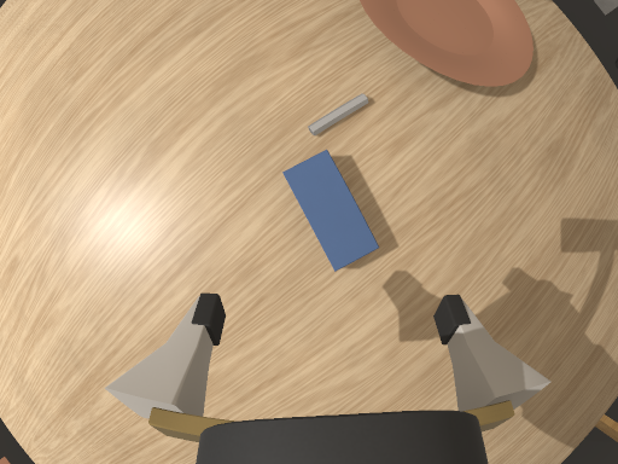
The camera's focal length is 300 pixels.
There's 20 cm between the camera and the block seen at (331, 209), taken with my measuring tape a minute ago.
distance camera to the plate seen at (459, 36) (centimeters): 21.4
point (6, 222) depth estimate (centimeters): 22.5
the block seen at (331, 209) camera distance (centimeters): 20
